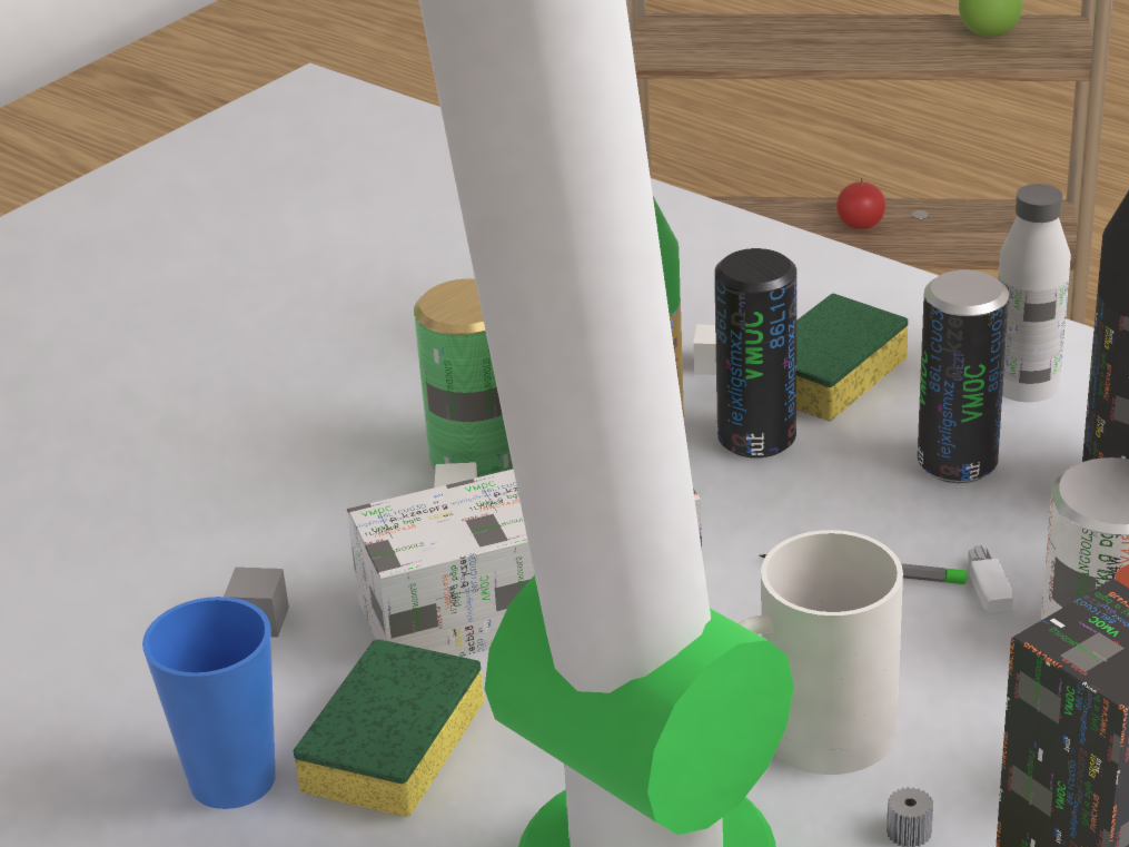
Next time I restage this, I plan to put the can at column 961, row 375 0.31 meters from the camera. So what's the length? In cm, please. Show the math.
Distance from the camera ≈ 150.0 cm
Opposite edges: (958, 482), (967, 271)
Apparent size = √((967 - 958)² + (482 - 271)²) = 211 px
Focal length ≈ 2340 px
Physical size = distance from the camera · apparent size / focal length = 150.0 · 211 / 2340 = 13.5 cm
